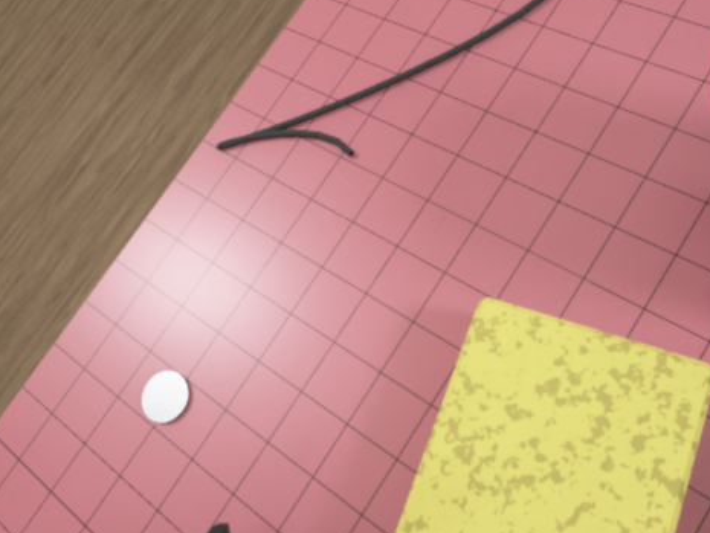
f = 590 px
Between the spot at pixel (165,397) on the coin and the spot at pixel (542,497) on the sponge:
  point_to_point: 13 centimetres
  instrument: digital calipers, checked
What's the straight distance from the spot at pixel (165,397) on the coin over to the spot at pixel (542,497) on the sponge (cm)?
13
